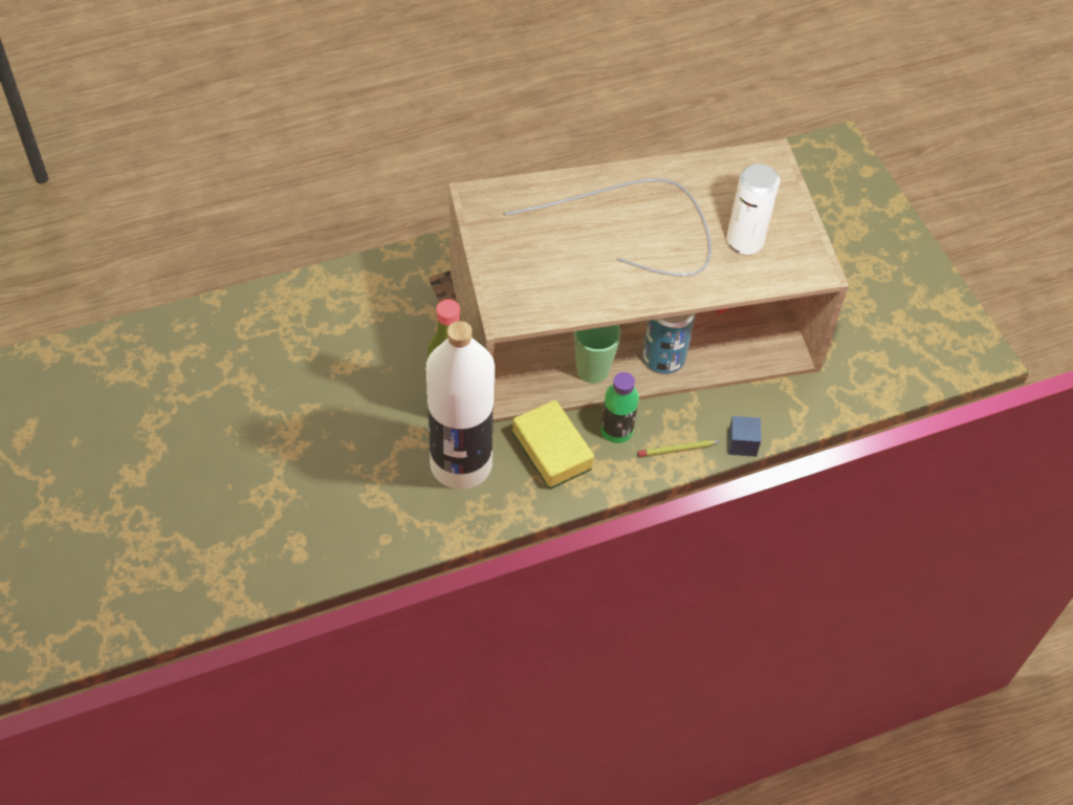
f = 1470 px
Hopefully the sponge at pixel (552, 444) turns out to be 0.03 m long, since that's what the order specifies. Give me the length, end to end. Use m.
The span of the sponge at pixel (552, 444) along its longest direction is 0.12 m.
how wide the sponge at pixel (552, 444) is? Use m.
Width-wise, the sponge at pixel (552, 444) comes in at 0.08 m.
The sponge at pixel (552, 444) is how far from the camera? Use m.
In camera coordinates, the sponge at pixel (552, 444) has a depth of 2.07 m.
